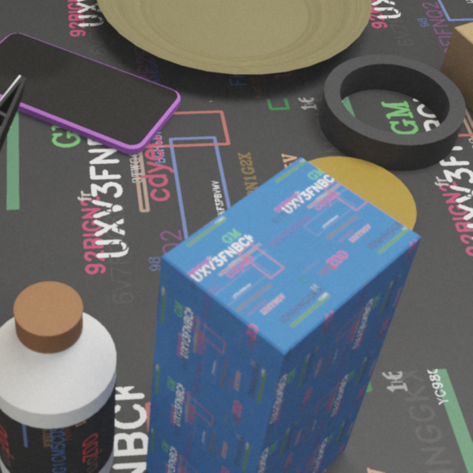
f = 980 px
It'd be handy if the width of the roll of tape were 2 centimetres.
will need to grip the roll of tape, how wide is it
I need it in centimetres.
10 centimetres
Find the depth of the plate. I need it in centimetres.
78 centimetres
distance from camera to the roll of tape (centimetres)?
72 centimetres
